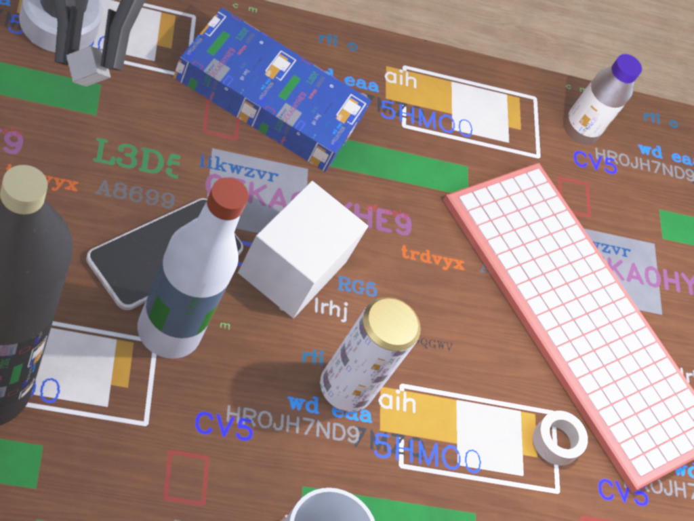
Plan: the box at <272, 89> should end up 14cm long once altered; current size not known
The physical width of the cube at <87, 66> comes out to 2cm.
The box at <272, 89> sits 142cm from the camera.
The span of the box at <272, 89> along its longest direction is 19cm.
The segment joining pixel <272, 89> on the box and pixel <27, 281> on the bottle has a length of 50cm.
